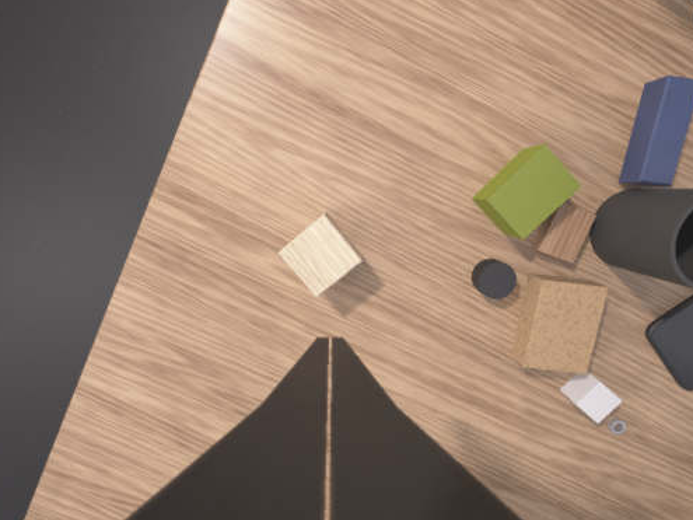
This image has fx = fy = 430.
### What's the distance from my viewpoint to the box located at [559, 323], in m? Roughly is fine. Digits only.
0.35

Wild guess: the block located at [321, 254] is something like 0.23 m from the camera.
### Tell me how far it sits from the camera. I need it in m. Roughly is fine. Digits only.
0.32

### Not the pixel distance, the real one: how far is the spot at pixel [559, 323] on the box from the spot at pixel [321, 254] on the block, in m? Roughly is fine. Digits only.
0.2

